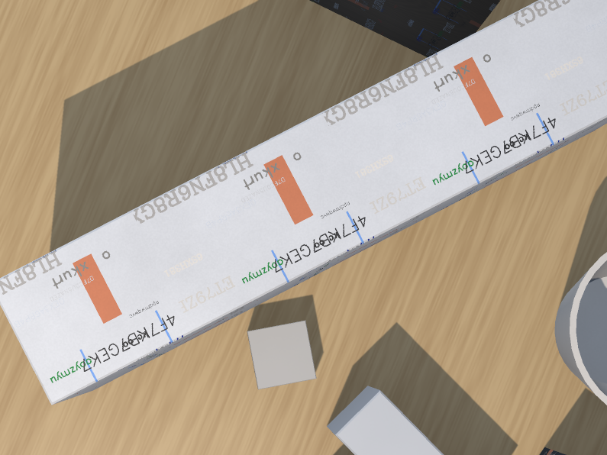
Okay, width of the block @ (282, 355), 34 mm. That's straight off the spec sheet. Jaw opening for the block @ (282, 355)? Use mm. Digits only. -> 34
